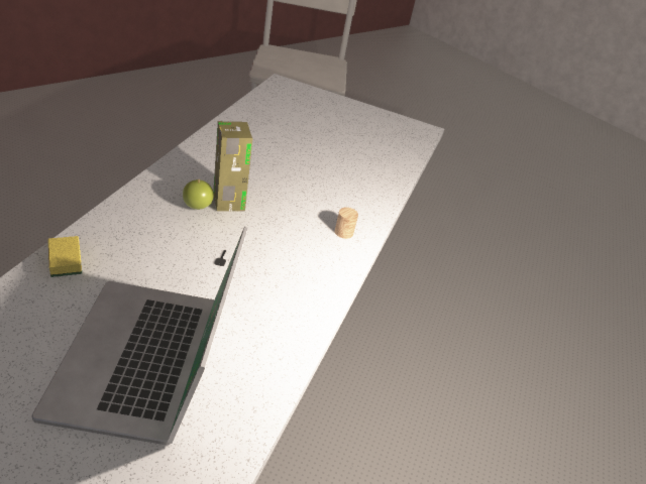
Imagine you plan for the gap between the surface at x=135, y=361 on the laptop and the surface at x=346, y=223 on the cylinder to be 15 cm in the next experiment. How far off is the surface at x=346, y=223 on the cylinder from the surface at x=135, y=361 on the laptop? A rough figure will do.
Close to 60 cm.
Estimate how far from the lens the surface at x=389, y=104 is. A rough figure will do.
The depth is 377 cm.
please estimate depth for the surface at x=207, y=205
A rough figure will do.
The camera is 145 cm from the surface at x=207, y=205.
